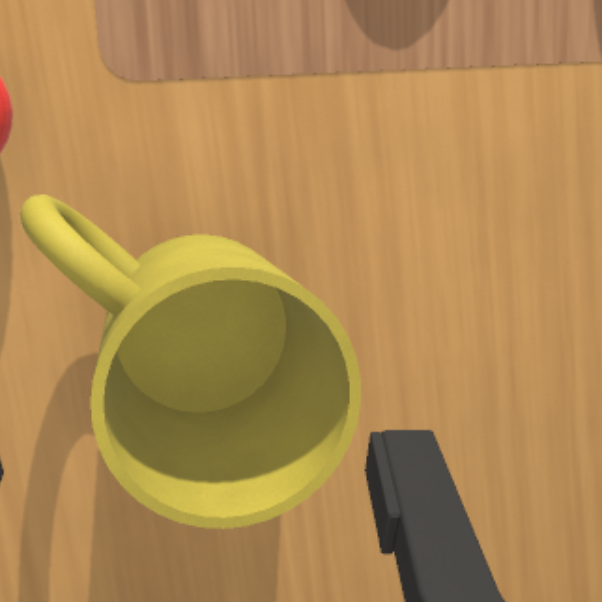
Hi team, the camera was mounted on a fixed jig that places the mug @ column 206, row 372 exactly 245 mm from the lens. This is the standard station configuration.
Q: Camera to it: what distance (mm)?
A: 245
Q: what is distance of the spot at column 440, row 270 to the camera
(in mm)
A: 263
